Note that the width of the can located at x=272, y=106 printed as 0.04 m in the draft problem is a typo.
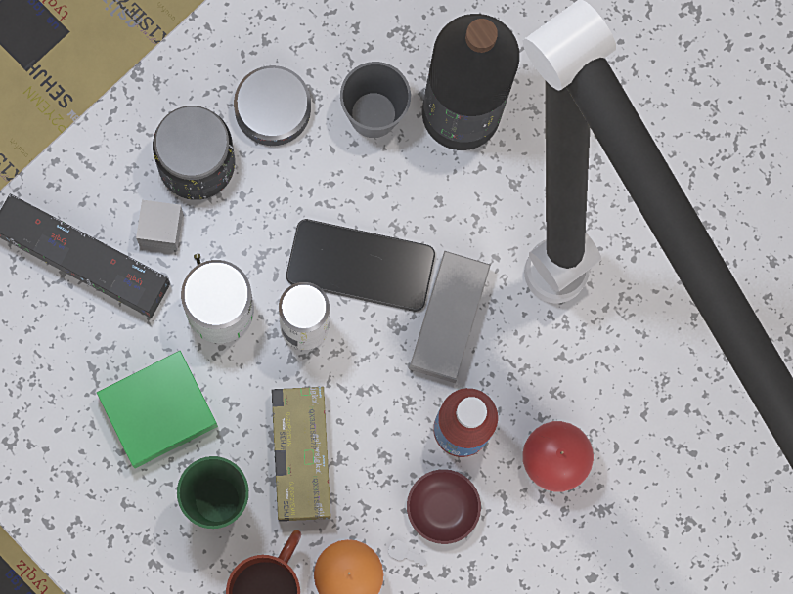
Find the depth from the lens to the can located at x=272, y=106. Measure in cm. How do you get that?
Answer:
True span ≈ 8.4 cm
Opposite edges: (234, 105), (310, 105)
Span in the image = 310 - 234 = 76 px
Focal length ≈ 2220 px
Depth = focal length × true span / span in the image = 2220 × 8.4 / 76 = 245.4 cm
